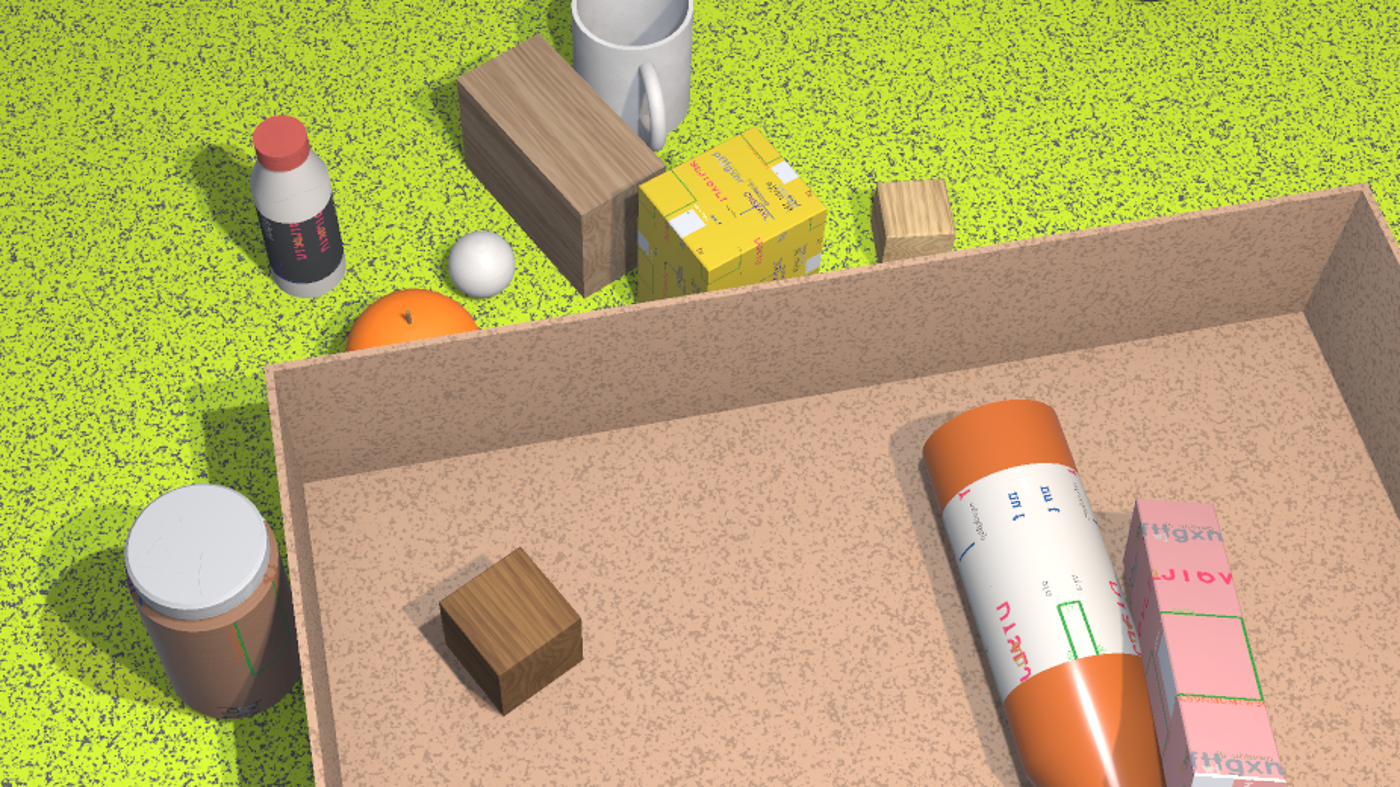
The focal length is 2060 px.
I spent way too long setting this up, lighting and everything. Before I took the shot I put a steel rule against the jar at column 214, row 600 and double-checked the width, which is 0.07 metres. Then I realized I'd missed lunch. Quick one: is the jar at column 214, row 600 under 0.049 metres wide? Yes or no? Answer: no
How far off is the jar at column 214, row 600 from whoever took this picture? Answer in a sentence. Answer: That's 0.971 metres.
